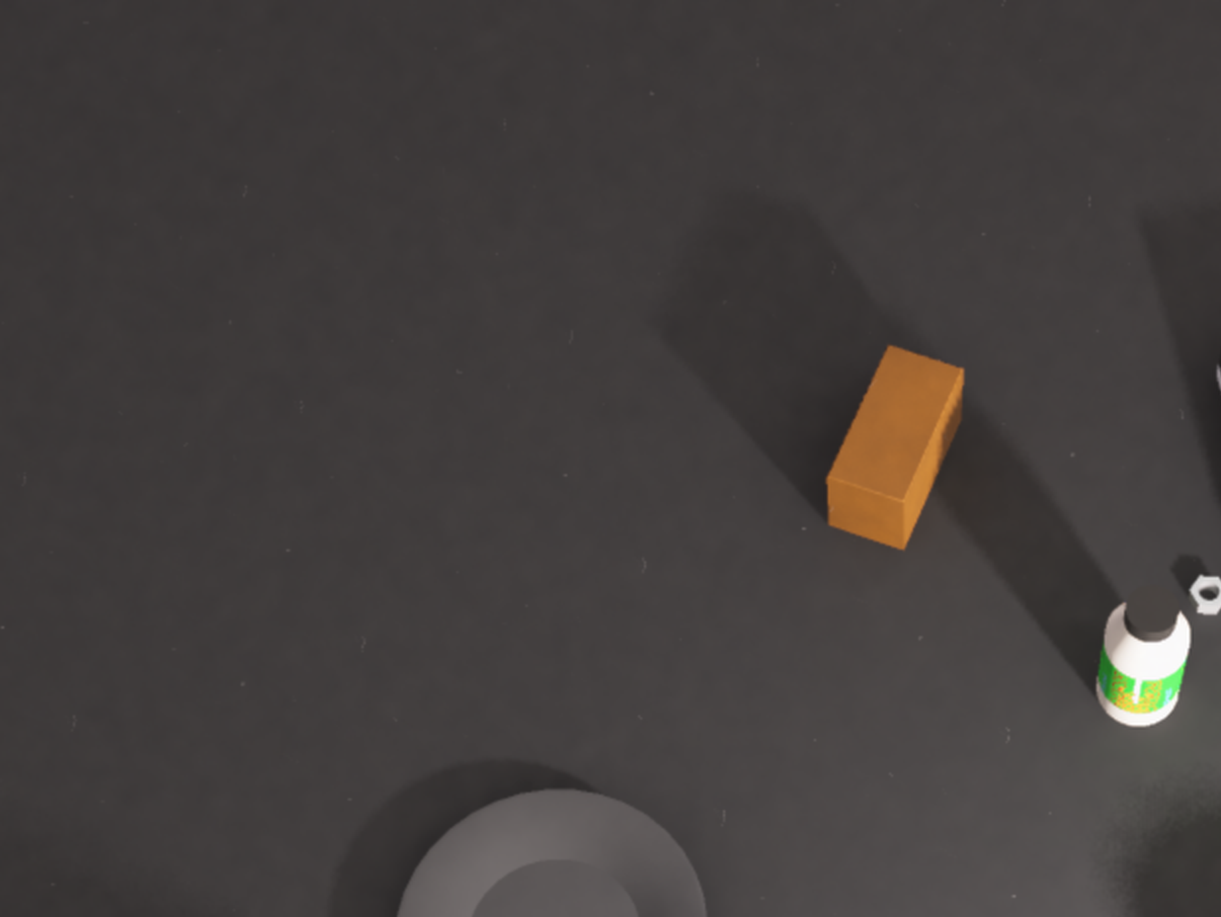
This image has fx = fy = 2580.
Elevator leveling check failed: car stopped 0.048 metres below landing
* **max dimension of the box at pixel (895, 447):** 0.1 metres
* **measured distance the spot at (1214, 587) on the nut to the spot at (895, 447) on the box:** 0.2 metres
